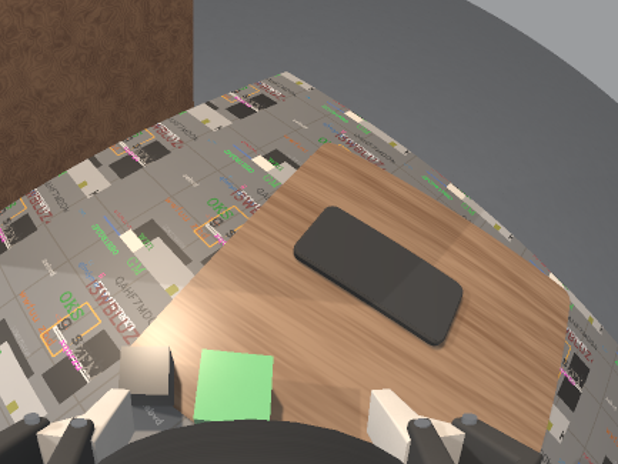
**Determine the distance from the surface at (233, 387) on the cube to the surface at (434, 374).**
16 cm

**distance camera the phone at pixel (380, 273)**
32 cm

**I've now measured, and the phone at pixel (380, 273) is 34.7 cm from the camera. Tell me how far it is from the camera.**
34.7 cm

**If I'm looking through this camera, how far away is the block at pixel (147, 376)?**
22.7 cm

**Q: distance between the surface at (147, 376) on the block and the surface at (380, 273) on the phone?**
21.2 cm

